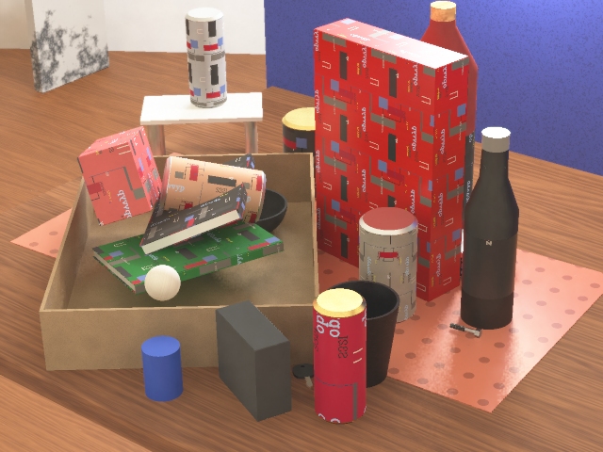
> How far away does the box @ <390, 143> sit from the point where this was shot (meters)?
1.51m.
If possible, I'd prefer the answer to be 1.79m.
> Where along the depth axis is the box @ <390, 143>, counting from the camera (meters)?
1.51m.
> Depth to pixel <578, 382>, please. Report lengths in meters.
1.4m.
